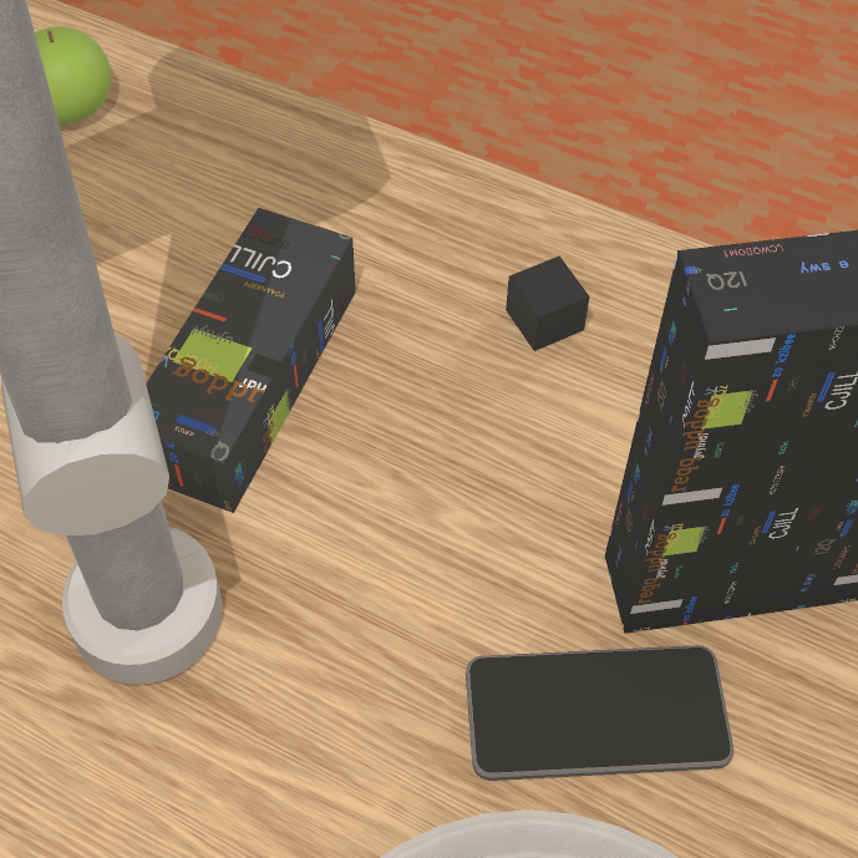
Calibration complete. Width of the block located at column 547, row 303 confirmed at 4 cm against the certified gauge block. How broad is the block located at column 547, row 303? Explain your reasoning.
True size ≈ 4.0 cm (your figure)
So the width is 4.0 cm.
